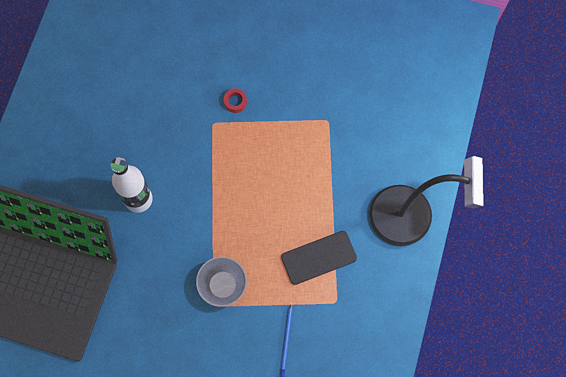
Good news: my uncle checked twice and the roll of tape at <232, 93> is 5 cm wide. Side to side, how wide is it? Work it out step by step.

True size ≈ 5.0 cm, as given
Answer: 5.0 cm
